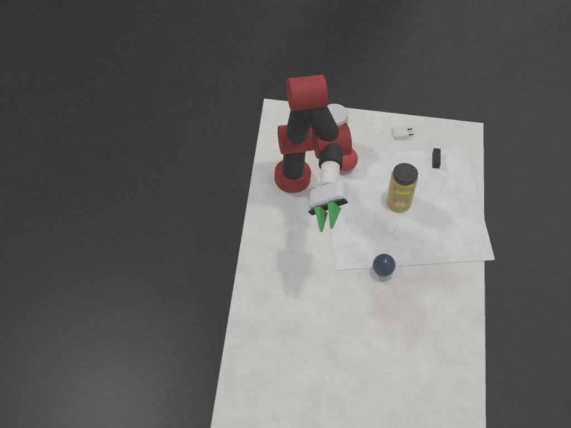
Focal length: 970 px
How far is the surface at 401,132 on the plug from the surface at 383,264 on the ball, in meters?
~0.46 meters
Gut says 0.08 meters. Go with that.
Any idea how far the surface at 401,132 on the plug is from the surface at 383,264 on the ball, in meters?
~0.46 meters
